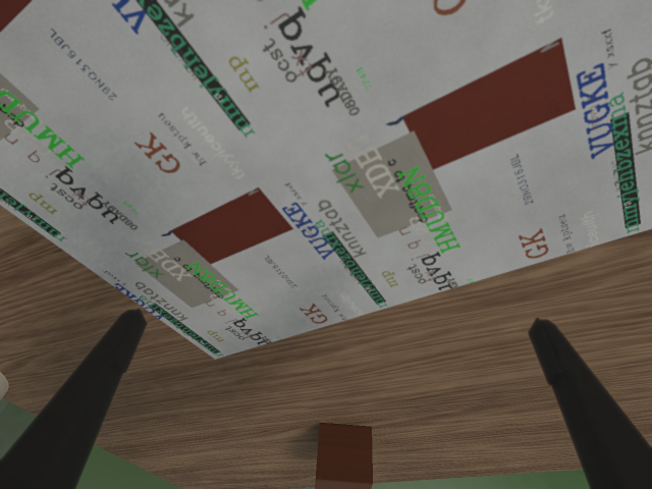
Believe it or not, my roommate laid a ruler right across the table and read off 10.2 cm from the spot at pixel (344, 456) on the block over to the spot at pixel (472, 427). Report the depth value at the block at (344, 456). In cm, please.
31 cm

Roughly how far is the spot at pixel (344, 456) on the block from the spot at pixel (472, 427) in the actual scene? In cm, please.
10.2 cm

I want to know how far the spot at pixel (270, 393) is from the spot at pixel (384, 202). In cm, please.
19.3 cm

